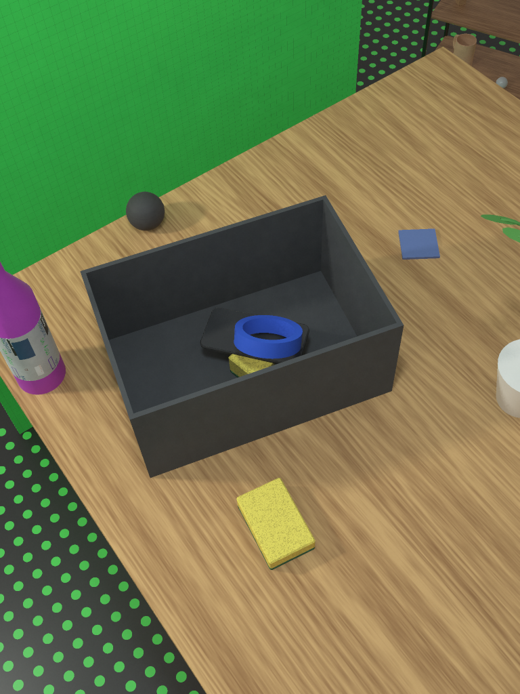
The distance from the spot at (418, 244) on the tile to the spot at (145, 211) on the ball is 18.3 inches.
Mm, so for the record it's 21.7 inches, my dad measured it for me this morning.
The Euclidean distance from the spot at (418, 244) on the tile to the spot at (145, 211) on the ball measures 21.7 inches.
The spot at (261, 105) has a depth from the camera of 87.6 inches.
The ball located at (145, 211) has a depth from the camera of 64.3 inches.
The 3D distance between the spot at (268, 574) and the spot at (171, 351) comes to 18 inches.
